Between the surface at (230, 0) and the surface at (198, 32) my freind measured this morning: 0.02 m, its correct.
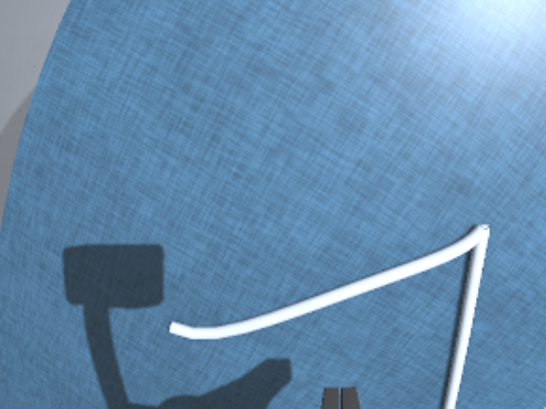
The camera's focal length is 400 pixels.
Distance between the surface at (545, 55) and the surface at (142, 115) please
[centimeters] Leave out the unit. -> 19
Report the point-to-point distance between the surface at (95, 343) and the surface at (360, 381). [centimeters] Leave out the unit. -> 16.3
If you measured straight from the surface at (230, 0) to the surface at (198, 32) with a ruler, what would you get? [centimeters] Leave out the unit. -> 2
